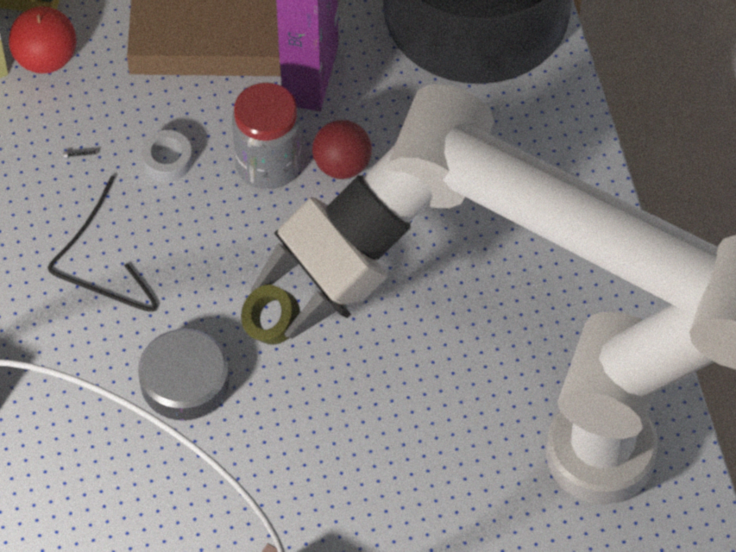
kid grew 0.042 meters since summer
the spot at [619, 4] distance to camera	3.39 meters
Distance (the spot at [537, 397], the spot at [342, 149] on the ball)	0.31 meters
